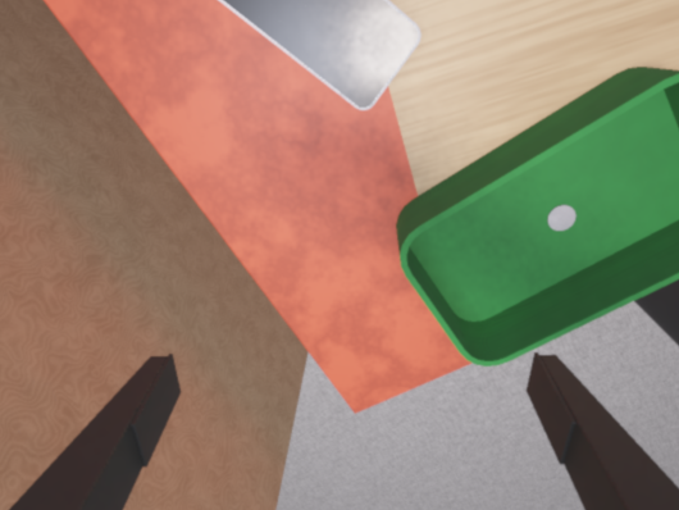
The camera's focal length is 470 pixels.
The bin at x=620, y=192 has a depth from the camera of 38.3 cm.
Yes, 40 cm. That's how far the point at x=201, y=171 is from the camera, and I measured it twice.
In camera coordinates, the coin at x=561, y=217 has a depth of 38.9 cm.
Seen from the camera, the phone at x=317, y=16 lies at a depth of 33.7 cm.
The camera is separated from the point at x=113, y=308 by 40.3 cm.
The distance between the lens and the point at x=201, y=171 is 40 cm.
